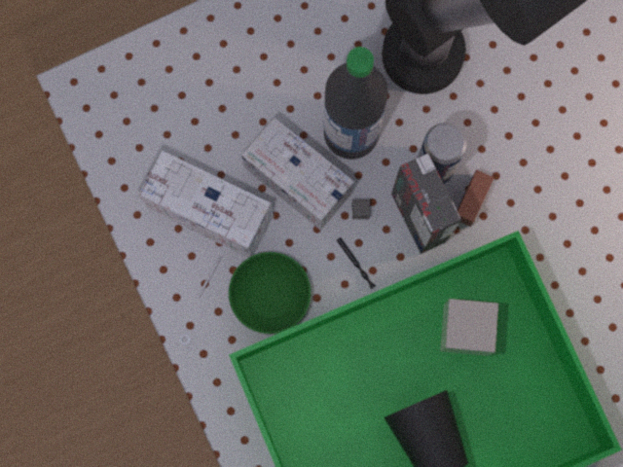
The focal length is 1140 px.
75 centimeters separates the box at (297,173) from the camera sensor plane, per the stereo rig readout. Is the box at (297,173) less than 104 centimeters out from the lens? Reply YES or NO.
YES

